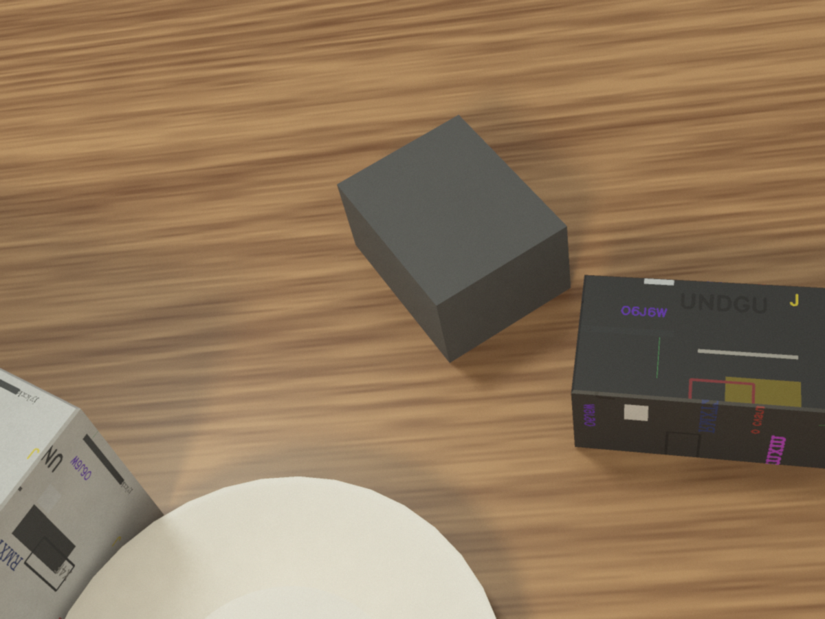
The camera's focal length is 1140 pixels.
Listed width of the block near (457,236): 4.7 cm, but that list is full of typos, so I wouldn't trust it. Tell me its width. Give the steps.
Distance ≈ 40.8 cm
Opposite edges: (383, 279), (530, 188)
Size in the image = √((530 - 383)² + (279 - 188)²) = 173 px
True size = distance · size in the image / focal length = 40.8 · 173 / 1140 = 6.2 cm
